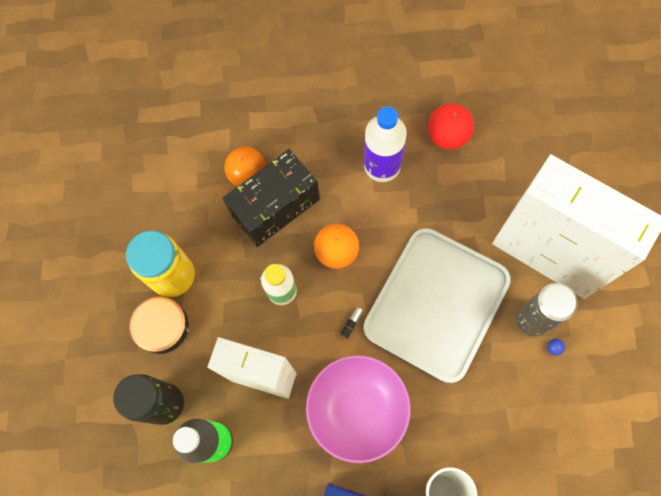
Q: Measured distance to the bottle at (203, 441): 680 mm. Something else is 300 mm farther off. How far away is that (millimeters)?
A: 980 mm
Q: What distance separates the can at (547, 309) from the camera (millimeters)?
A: 725 mm
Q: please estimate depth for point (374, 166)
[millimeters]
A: 857 mm
